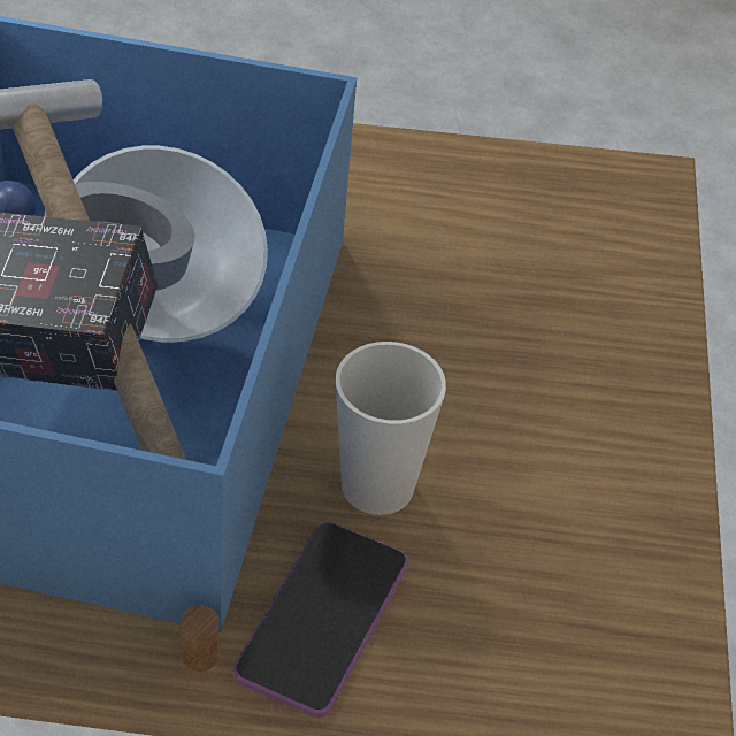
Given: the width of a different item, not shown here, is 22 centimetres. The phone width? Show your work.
Depth: about 115.2 cm
Edge pixels: (276, 593), (367, 642)
Size in pixels = sqrt((367 - 276)^2 + (642 - 593)^2) = 103 px
Focal length: about 1700 px
True size = depth * size in pixels / focal length = 115.2 * 103 / 1700 = 7.0 cm
